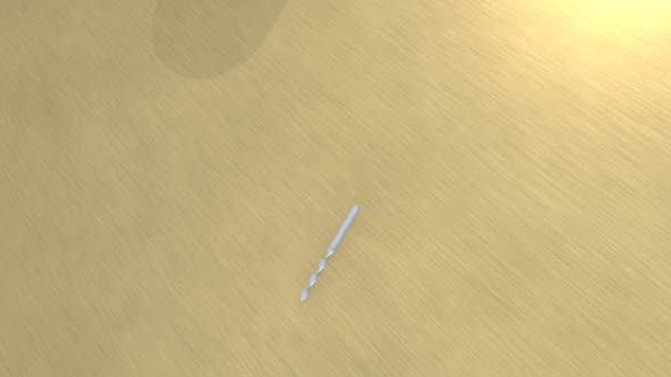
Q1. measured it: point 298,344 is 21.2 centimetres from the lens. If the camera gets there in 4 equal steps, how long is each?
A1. 5.3 centimetres.

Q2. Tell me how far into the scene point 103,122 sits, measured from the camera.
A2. 28 centimetres.

